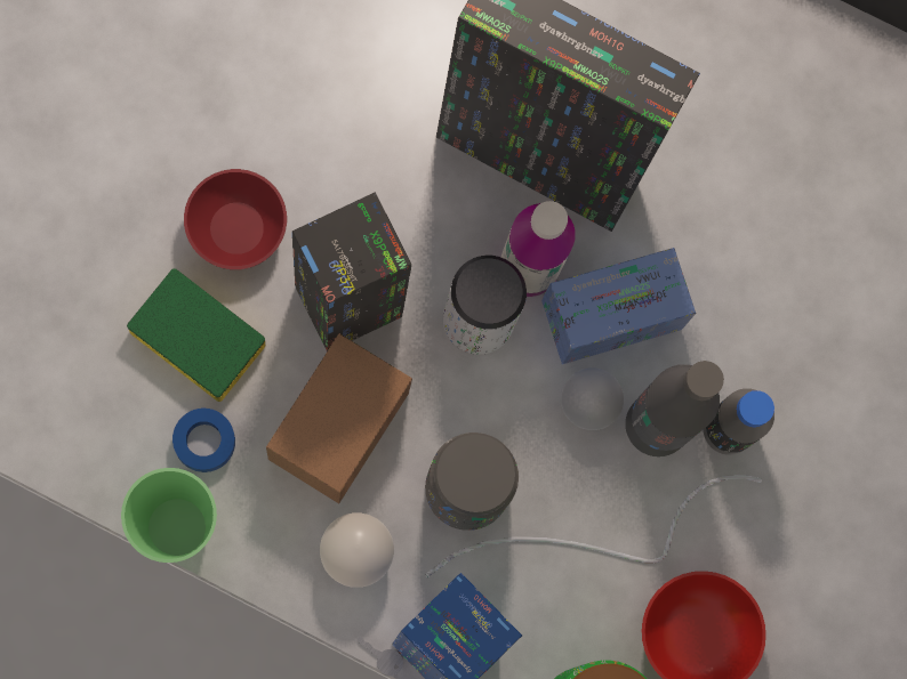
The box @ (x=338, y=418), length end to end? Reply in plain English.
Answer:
The overall length of the box @ (x=338, y=418) works out to 0.13 meters.
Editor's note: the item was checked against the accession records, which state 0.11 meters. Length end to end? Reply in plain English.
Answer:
The longest visible dimension of the box @ (x=338, y=418) is 0.11 meters.
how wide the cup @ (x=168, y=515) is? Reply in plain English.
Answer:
The physical width of the cup @ (x=168, y=515) comes out to 0.07 meters.
